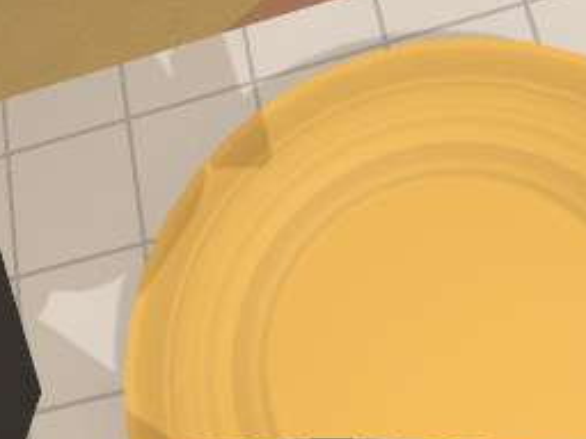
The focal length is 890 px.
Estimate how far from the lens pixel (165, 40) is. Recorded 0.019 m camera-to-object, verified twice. Roughly 1.269 m. The 0.019 m figure must have the wrong number or unit.
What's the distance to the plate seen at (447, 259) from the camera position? 0.292 m
